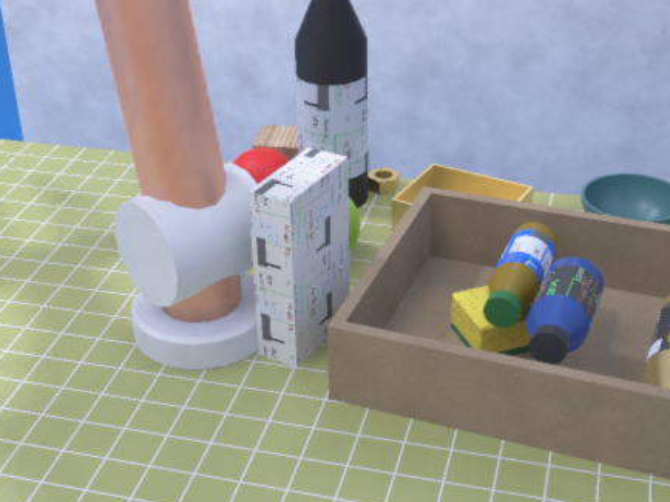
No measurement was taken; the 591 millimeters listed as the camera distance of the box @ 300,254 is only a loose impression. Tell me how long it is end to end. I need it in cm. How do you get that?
Depth ~ 99.8 cm
Endpoints: (298, 155), (301, 362)
Size in the image = sqrt((301 - 298)**2 + (362 - 155)**2) = 207 px
Focal length ~ 1140 px
True size = depth * size in the image / focal length = 99.8 * 207 / 1140 = 18.1 cm
